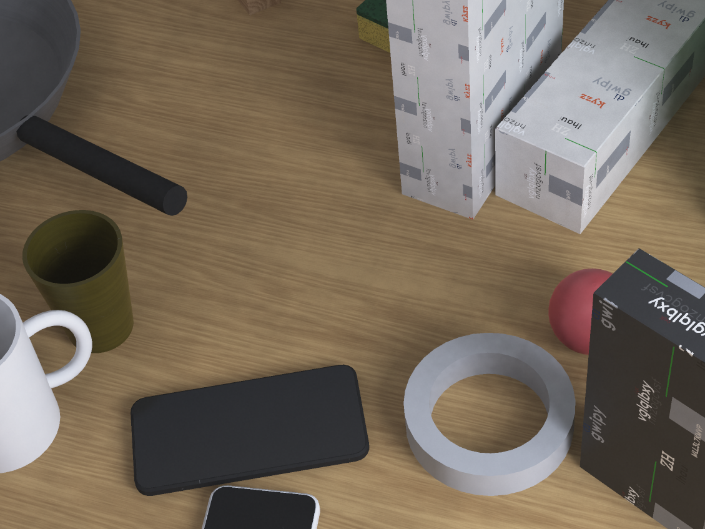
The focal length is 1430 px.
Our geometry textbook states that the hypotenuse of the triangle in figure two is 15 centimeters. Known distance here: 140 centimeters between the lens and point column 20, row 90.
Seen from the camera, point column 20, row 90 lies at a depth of 140 centimeters.
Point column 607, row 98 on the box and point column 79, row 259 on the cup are 46 centimeters apart.
